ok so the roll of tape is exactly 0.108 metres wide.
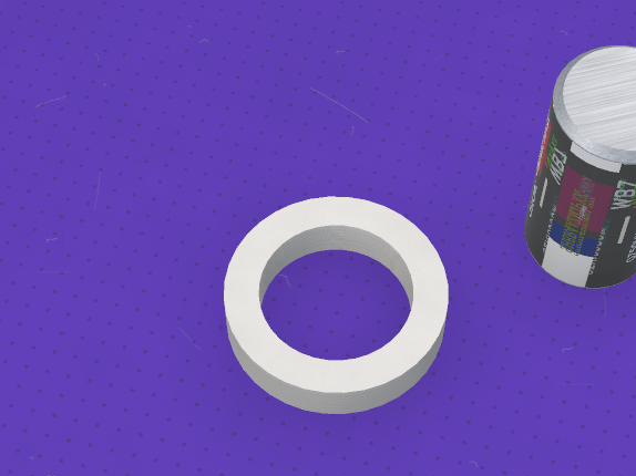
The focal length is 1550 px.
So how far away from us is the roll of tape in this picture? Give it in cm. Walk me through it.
True size = 10.8 cm, as given
Edge pixels: (225, 305), (447, 305)
Size in pixels = 447 - 225 = 222 px
Distance from the camera = focal length * true size / size in pixels = 1550 * 10.8 / 222 = 75.4 cm
